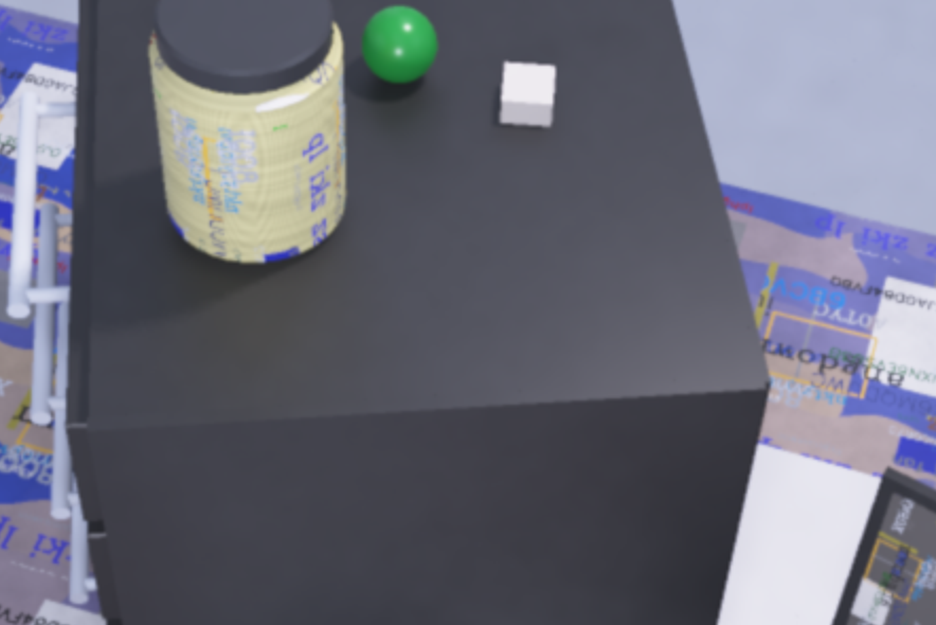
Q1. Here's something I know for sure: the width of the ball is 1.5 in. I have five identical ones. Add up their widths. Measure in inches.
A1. 7.5 in

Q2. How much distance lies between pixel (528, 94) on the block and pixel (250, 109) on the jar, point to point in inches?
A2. 7.8 in

